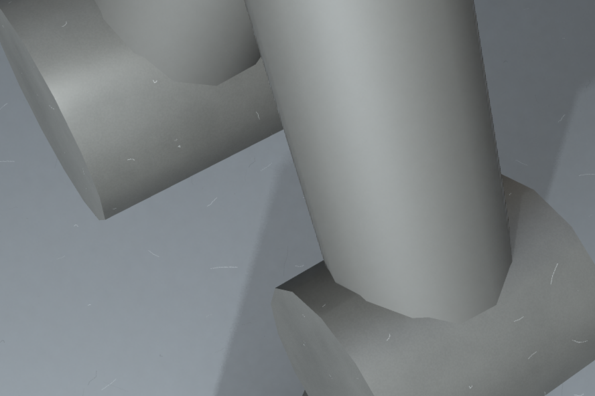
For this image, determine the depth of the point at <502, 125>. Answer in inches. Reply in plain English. The camera is separated from the point at <502, 125> by 27.9 inches.
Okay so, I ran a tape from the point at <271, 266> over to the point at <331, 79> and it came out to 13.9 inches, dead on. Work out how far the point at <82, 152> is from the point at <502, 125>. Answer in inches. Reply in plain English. A straight line from the point at <82, 152> to the point at <502, 125> would be 18.1 inches long.
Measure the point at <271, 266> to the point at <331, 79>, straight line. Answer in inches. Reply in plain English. The straight-line distance between the point at <271, 266> and the point at <331, 79> is 13.9 inches.
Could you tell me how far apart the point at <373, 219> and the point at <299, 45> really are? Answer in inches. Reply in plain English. Measured point to point, the point at <373, 219> and the point at <299, 45> are 2.9 inches apart.
